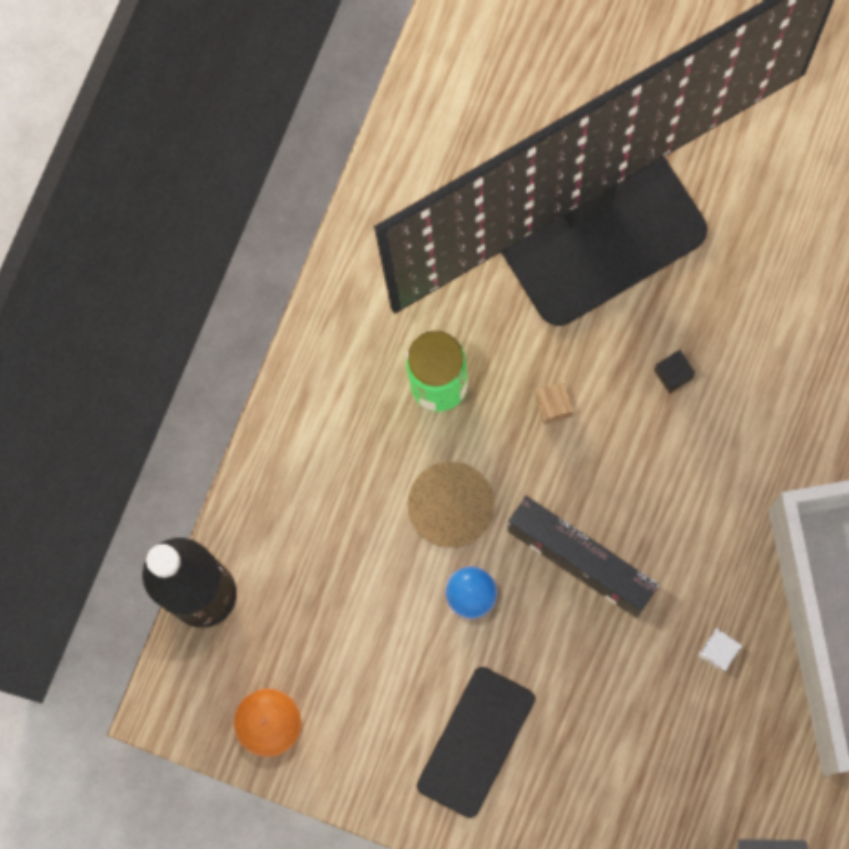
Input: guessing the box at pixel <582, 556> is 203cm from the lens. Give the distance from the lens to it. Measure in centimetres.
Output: ~237cm
